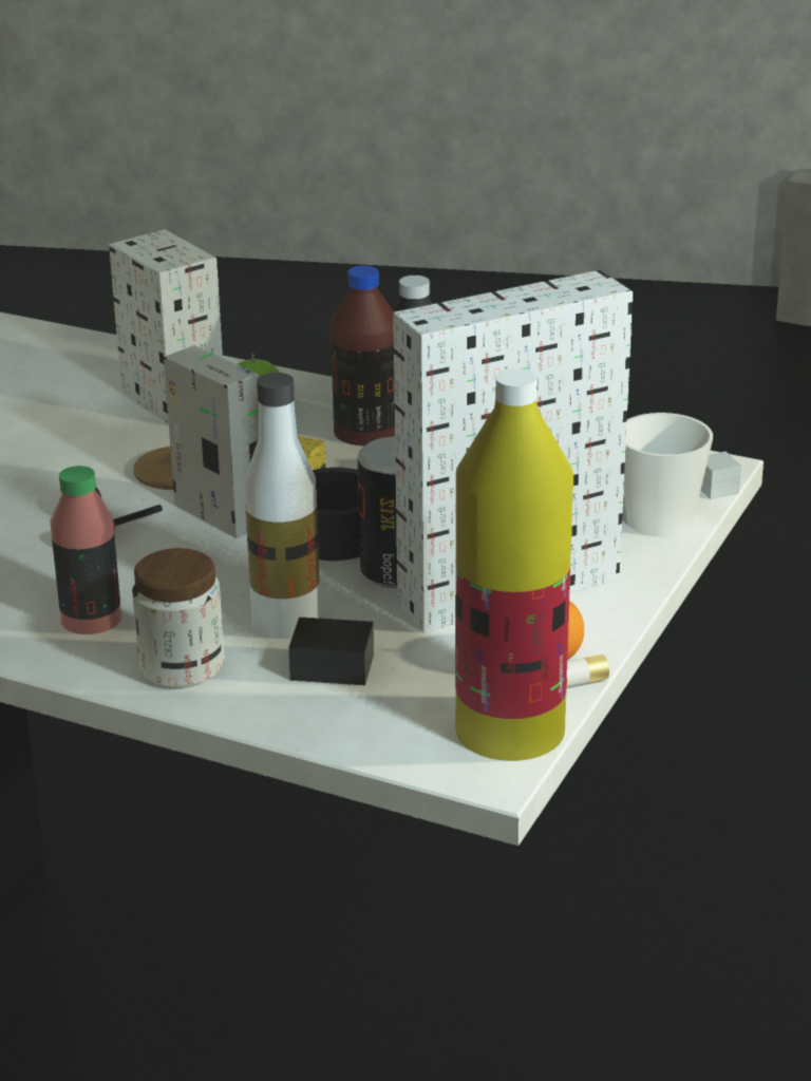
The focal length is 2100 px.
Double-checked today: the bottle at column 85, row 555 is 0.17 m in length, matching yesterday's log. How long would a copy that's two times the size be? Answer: It works out to 0.34 m.
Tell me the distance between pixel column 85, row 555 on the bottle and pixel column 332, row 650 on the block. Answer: It comes to 0.26 m.
